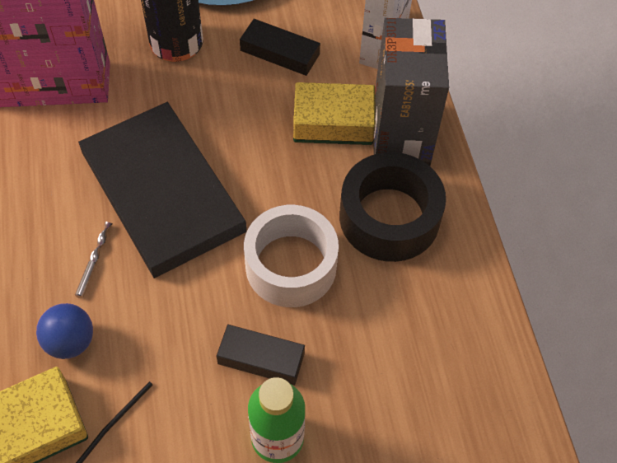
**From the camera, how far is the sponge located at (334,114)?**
Somewhere near 105.8cm.

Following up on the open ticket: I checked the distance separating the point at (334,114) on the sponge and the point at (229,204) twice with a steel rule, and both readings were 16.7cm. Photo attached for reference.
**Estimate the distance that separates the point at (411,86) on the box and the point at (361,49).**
I get 20.2cm.

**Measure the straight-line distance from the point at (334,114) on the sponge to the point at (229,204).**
No need to estimate: it's 16.7cm.

